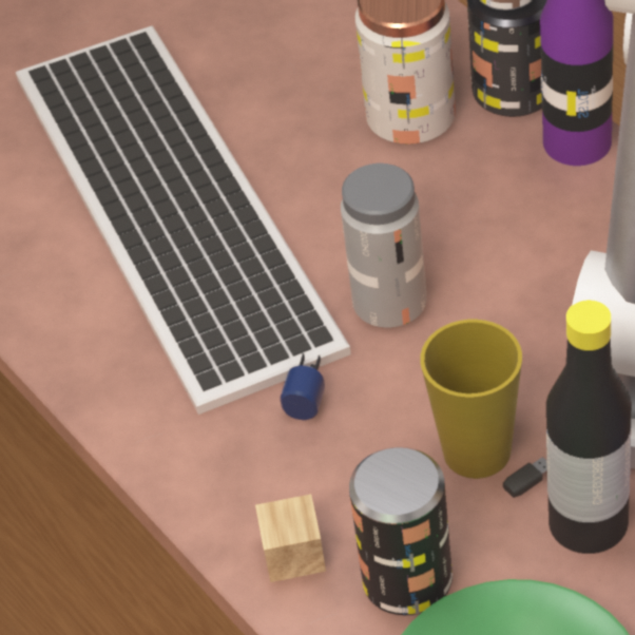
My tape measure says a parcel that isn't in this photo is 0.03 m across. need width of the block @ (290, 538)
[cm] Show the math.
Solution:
Depth ≈ 154.9 cm
Edge pixels: (262, 543), (318, 532)
Size in the image = √((318 − 262)² + (543 − 532)²) = 57 px
Focal length ≈ 2150 px
Real size = depth × size in the image ÷ focal length = 154.9 × 57 ÷ 2150 = 4.1 cm
